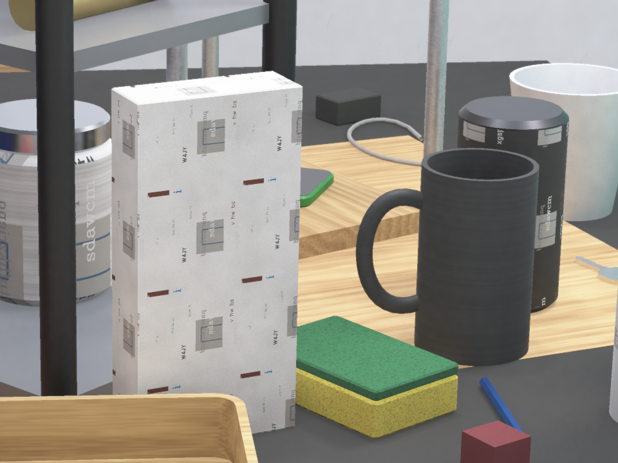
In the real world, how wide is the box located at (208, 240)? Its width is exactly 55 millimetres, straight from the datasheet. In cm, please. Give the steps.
True span ≈ 5.5 cm (given)
There's nothing to calculate: the width is 5.5 cm.
